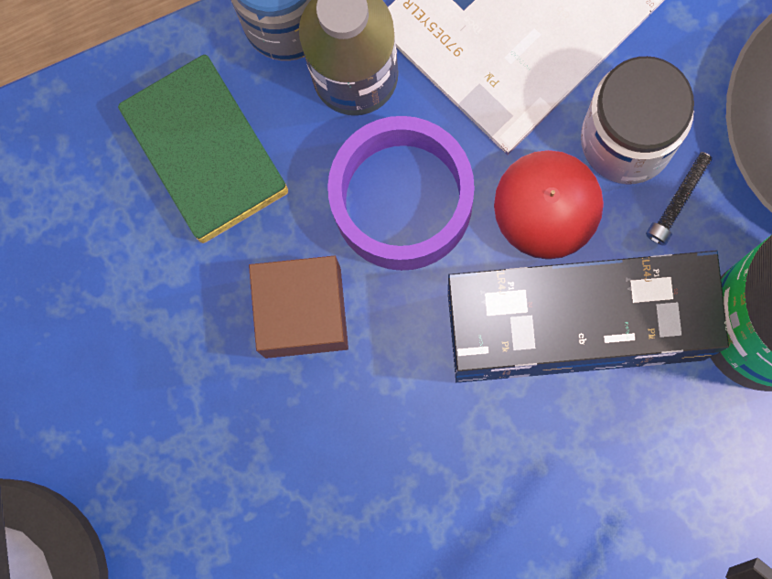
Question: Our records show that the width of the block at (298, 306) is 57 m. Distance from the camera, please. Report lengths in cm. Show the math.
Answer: 57 m can't be right, so I'll go by the picture.
Physical size ≈ 5.7 cm
Endpoints: (253, 311), (343, 302)
Size in pixels = √((343 − 253)² + (311 − 302)²) = 90 px
Focal length ≈ 1580 px
Depth = focal length × physical size ÷ size in pixels = 1580 × 5.7 ÷ 90 = 100.1 cm
